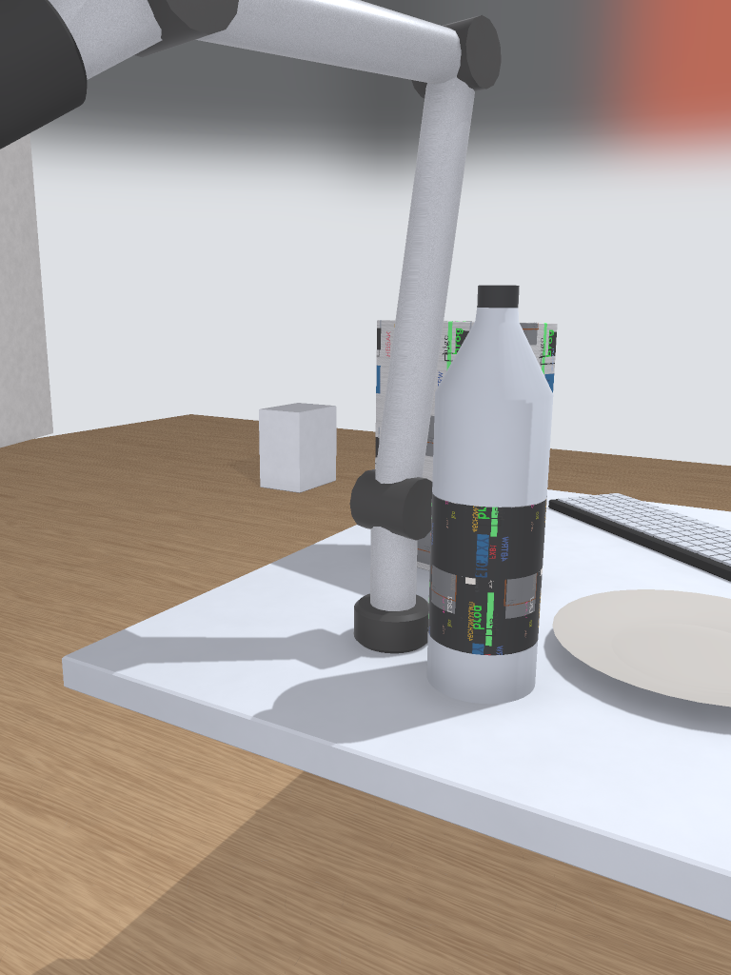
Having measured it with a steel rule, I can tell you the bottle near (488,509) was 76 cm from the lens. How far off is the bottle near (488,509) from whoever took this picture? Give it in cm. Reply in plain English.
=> 76 centimetres from the camera.
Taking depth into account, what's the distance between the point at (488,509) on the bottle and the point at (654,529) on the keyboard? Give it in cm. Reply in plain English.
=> 73.5 centimetres
